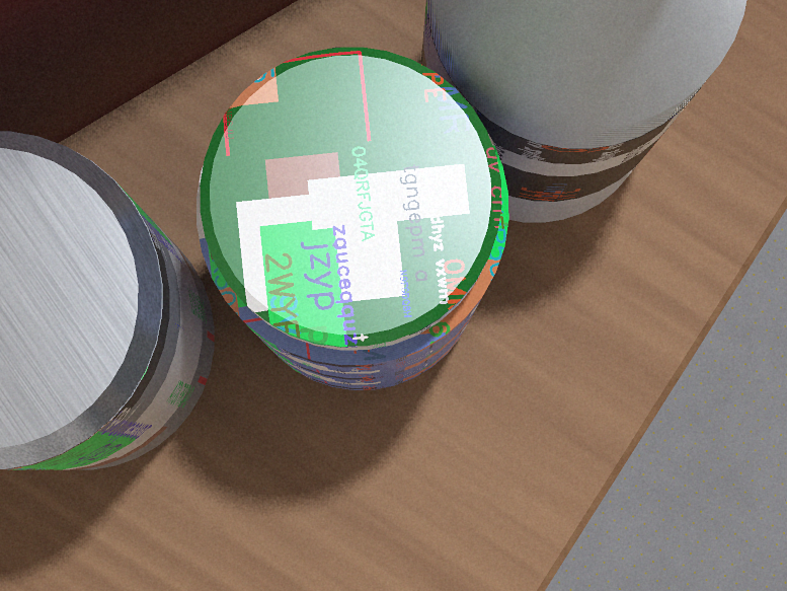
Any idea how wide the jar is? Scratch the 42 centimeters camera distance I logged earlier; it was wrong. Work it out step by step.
Distance from the camera ≈ 36.0 cm
Edges: (213, 136), (486, 288)
Span in pixels = √((486 − 213)² + (288 − 136)²) = 312 px
Focal length ≈ 1930 px
Physical span = distance from the camera × span in pixels ÷ focal length = 36.0 × 312 ÷ 1930 = 5.8 cm
